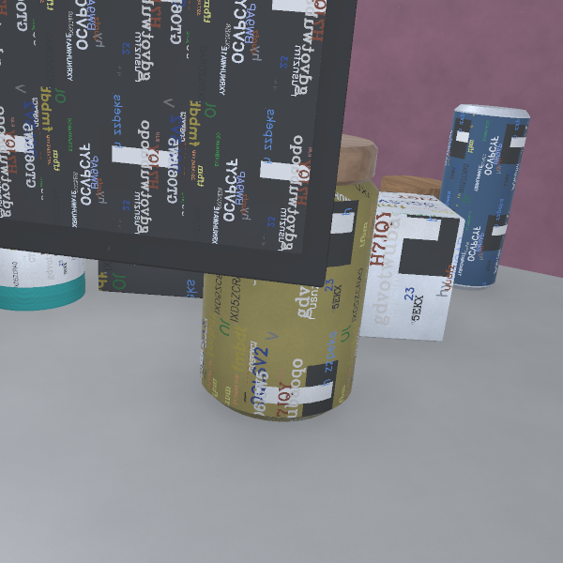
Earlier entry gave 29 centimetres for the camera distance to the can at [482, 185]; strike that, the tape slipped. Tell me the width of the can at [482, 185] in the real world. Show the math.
Distance from the camera ≈ 44.7 cm
Opposite edges: (440, 190), (512, 203)
Apparent size = √((512 - 440)² + (203 - 190)²) = 73 px
Focal length ≈ 600 px
Physical size = distance from the camera × apparent size / focal length = 44.7 × 73 / 600 = 5.4 cm
